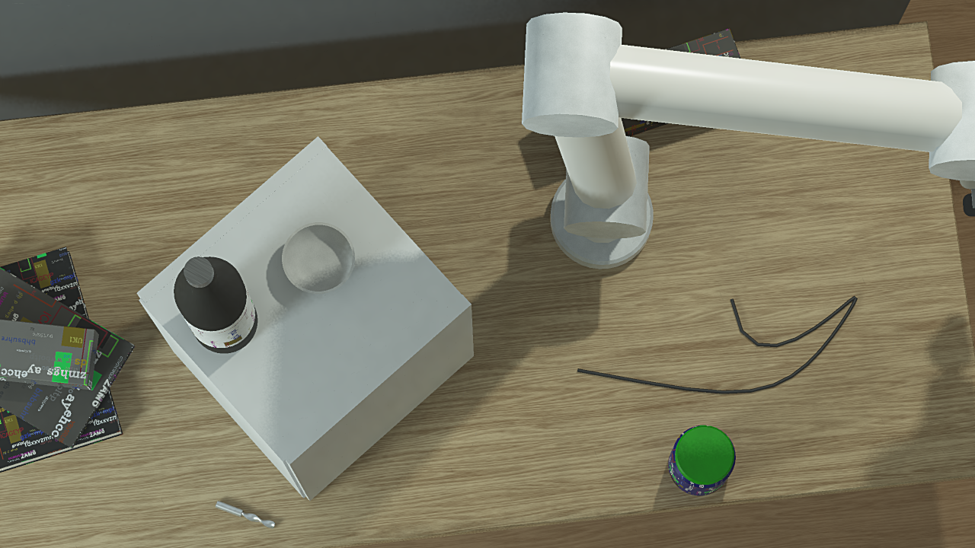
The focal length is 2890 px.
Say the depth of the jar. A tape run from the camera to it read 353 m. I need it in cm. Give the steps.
353 m can't be right, so I'll go by the picture.
True size ≈ 7.7 cm
Endpoints: (673, 446), (730, 474)
Size in pixels = √((730 - 673)² + (474 - 446)²) = 64 px
Depth = focal length × true size / size in pixels = 2890 × 7.7 / 64 = 347.7 cm
